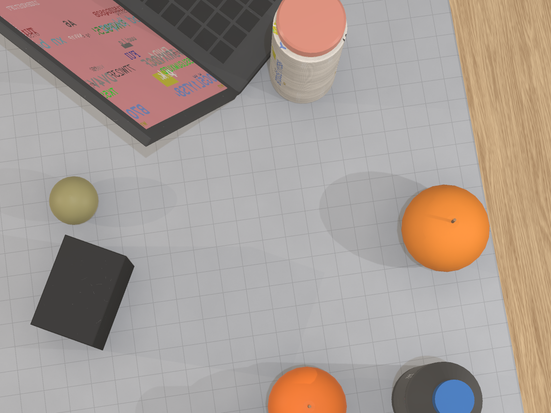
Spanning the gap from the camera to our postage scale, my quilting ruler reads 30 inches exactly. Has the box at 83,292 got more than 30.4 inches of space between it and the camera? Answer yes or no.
yes

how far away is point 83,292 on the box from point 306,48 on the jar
The straight-line distance between point 306,48 on the jar and point 83,292 on the box is 10.7 inches.

